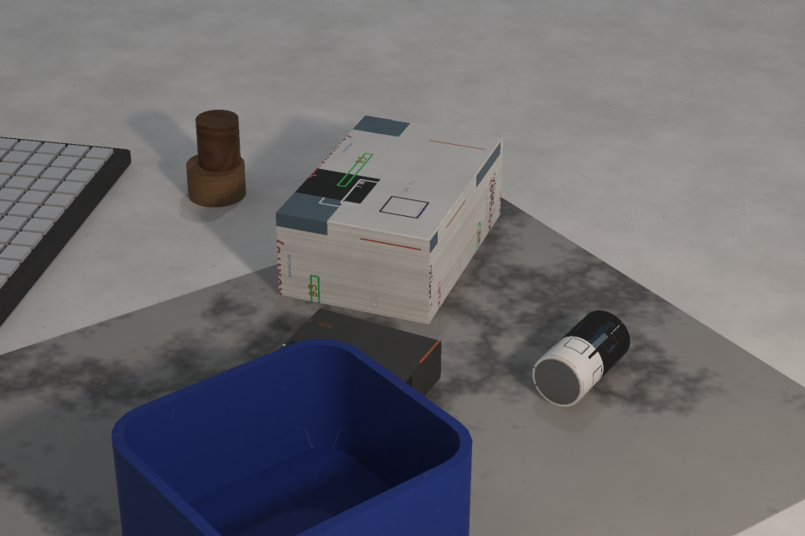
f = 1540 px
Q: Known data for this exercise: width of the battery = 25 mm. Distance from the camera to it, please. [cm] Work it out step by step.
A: Real size = 2.5 cm (as stated)
Opposite edges: (561, 338), (600, 377)
Size in the image = √((600 - 561)² + (377 - 338)²) = 55 px
Depth = focal length · real size / size in the image = 1540 · 2.5 / 55 = 70.0 cm
